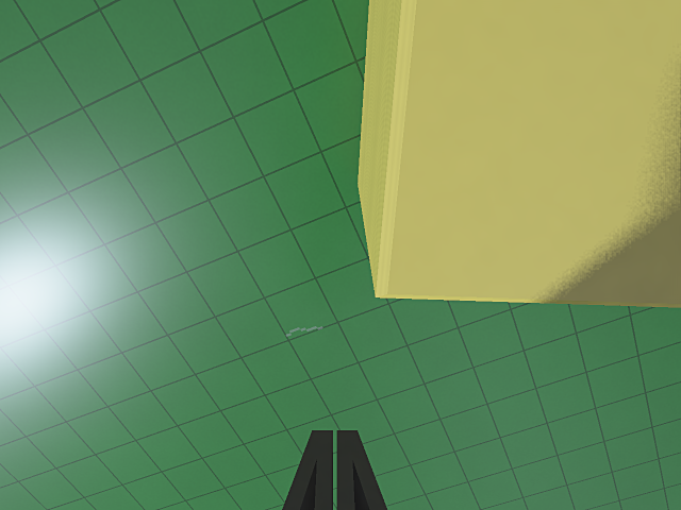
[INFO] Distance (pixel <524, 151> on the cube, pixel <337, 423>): 0.12 metres
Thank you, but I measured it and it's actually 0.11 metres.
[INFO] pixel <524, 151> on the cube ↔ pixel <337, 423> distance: 0.11 metres
